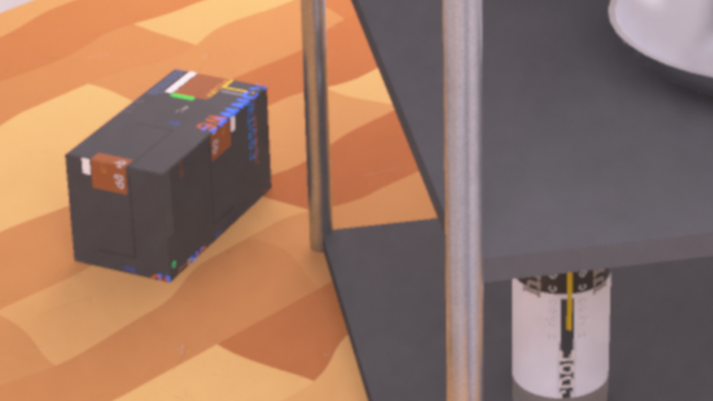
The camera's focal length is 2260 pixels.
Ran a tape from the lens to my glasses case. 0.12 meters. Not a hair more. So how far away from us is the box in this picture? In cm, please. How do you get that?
True size ≈ 9.3 cm
Endpoints: (121, 110), (219, 236)
Size in pixels = √((219 − 121)² + (236 − 110)²) = 160 px
Distance = focal length × true size / size in pixels = 2260 × 9.3 / 160 = 131.4 cm
